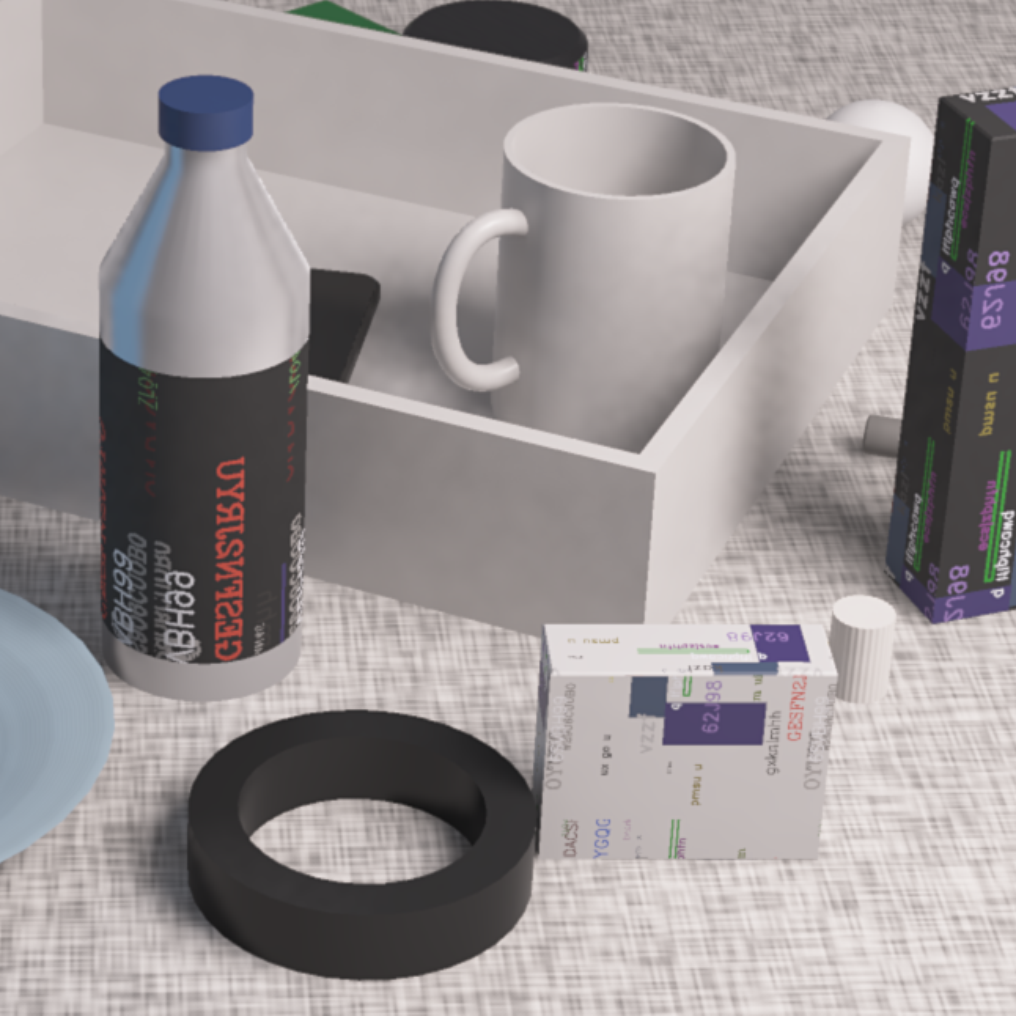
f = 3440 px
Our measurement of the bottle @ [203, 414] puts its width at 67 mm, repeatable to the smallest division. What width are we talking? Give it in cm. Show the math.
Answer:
Physical size ≈ 6.7 cm, as given
Answer: 6.7 cm
